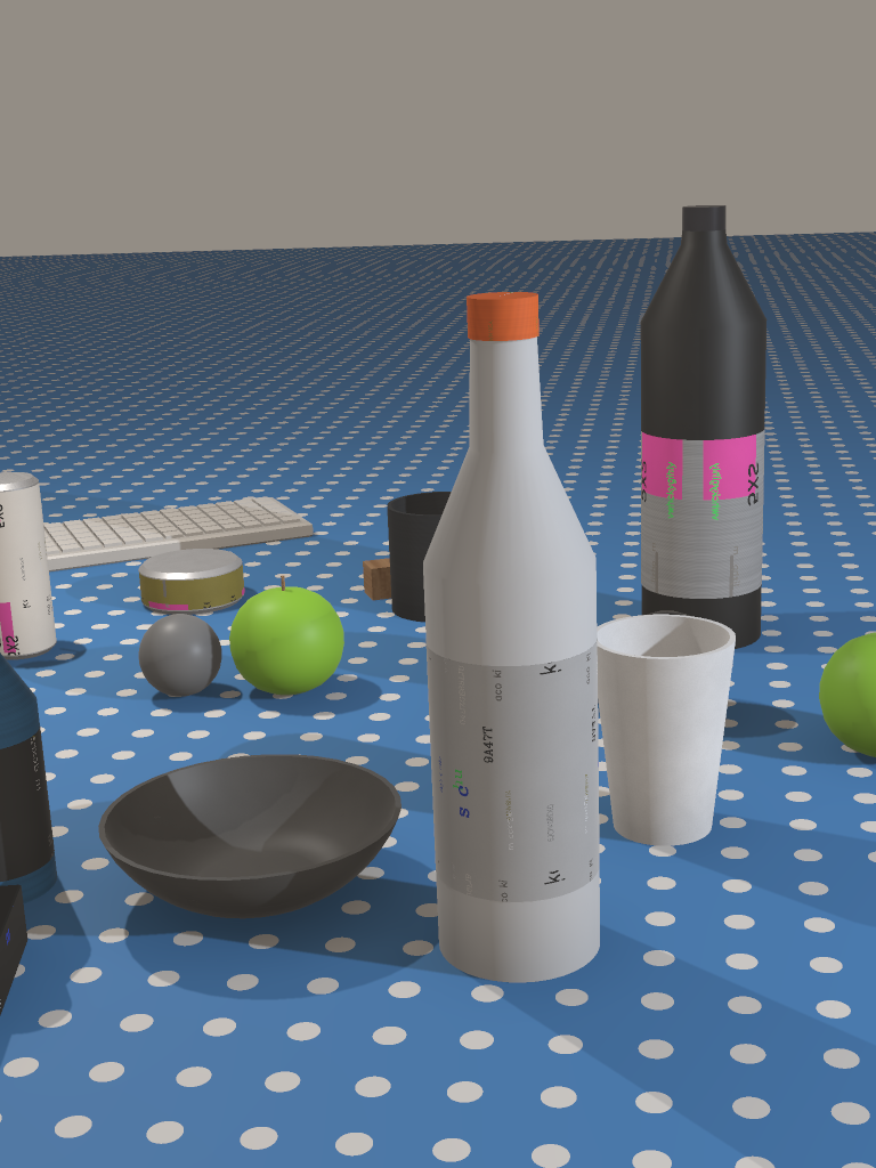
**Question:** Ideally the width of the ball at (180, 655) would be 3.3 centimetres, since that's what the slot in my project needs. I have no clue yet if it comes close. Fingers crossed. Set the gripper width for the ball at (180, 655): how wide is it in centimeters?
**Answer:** 5.5 centimetres wide.

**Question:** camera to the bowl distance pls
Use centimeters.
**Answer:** That's 85.1 centimetres.

